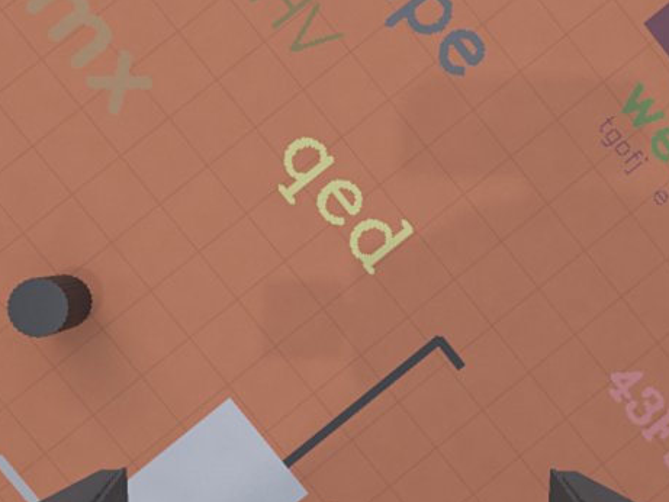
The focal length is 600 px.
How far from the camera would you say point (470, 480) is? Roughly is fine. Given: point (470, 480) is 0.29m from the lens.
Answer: 0.29m
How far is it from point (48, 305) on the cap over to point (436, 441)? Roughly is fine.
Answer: Approx. 0.19m
